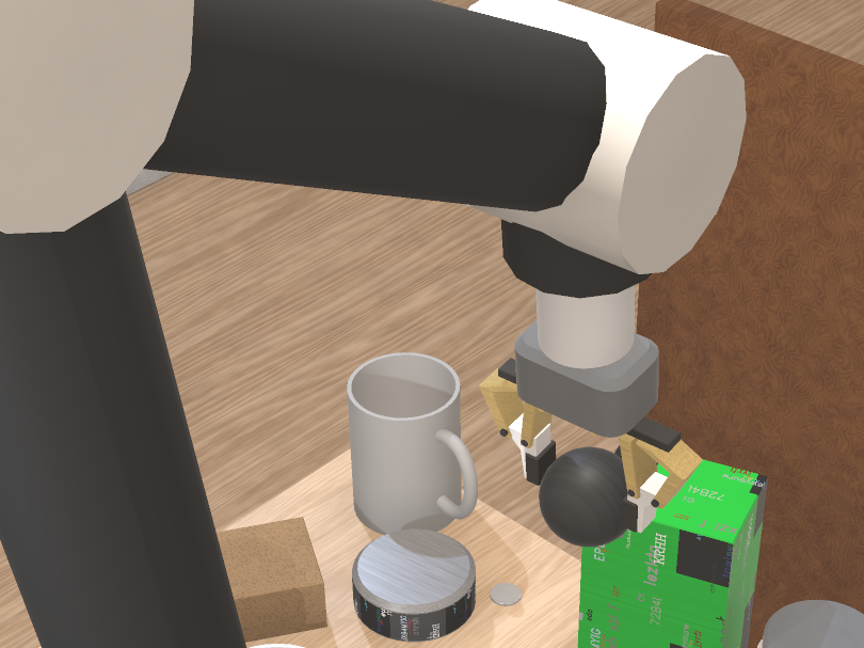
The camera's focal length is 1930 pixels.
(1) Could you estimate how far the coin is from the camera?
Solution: Approximately 52.8in.
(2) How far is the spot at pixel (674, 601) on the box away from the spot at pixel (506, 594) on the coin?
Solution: Approximately 7.3in.
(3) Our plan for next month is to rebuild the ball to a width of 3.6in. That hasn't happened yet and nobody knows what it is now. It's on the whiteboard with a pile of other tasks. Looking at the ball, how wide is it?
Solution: Approximately 1.9in.
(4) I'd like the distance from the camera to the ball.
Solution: Approximately 41.9in.
